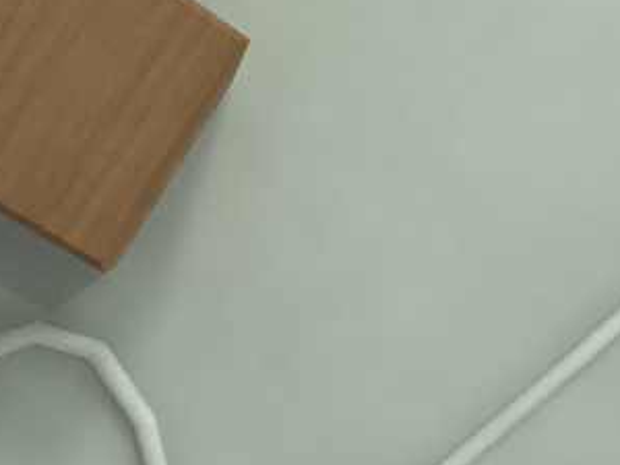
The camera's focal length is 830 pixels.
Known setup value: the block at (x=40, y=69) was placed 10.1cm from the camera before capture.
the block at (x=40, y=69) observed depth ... 10.1cm
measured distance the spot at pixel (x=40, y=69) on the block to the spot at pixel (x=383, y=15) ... 6.1cm
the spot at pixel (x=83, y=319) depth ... 13.4cm
